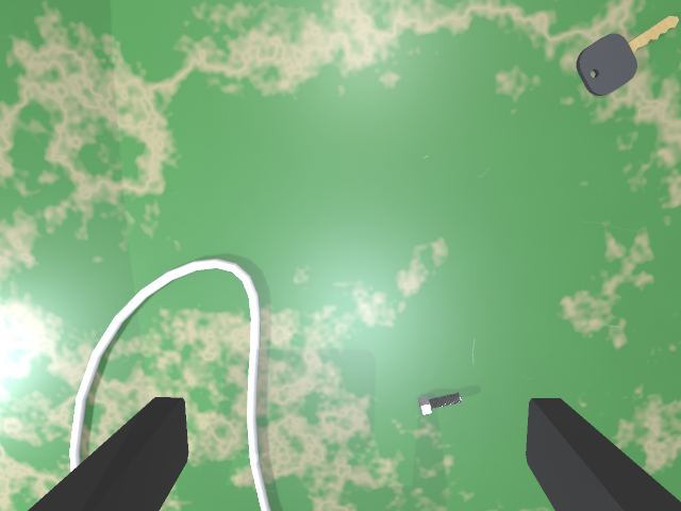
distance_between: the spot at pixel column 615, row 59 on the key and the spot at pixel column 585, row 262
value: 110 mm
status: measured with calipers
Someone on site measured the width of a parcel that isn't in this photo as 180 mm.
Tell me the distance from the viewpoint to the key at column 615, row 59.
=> 242 mm
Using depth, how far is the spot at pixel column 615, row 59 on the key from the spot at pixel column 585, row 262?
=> 110 mm
